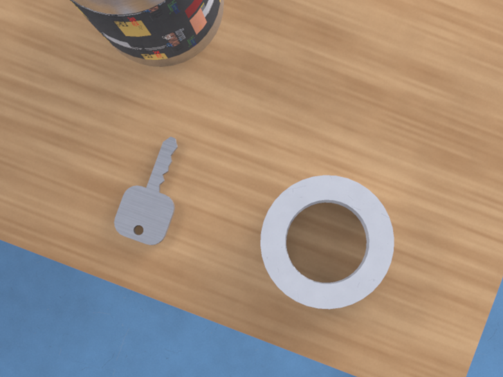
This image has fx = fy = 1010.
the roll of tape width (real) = 5 centimetres
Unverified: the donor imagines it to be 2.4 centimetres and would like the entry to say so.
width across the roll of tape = 5 centimetres
